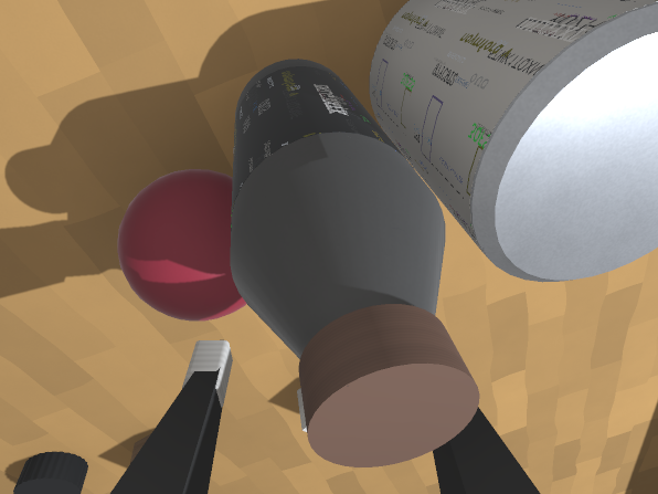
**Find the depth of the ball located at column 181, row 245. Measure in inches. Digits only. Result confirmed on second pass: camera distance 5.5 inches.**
5.5

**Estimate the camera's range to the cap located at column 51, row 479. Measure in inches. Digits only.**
10.7

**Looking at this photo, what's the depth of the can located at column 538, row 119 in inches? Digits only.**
3.3

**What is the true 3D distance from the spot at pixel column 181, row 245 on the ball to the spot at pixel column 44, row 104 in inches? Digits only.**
3.3

